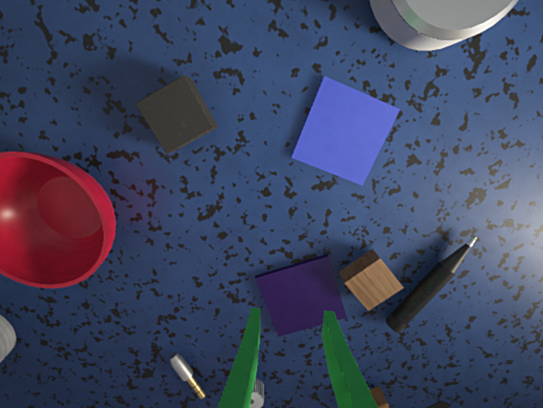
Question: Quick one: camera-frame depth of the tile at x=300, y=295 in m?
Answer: Around 0.243m.

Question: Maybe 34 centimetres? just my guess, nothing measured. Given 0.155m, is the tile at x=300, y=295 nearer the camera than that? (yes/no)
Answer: No.

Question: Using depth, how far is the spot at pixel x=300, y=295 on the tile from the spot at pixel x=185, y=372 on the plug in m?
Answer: Around 0.133m.

